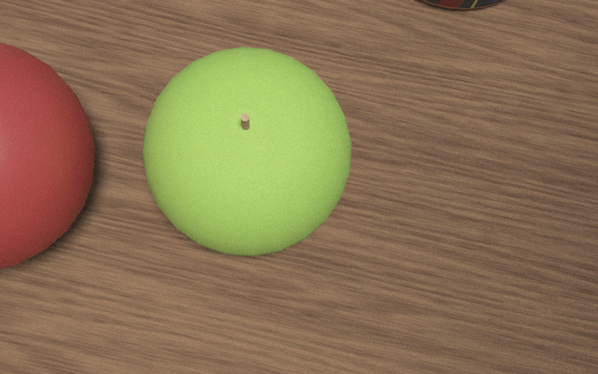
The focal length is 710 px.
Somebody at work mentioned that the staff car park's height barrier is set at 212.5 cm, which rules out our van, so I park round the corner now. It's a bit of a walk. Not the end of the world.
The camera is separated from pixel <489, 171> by 29.7 cm.
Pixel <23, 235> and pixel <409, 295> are 14.8 cm apart.
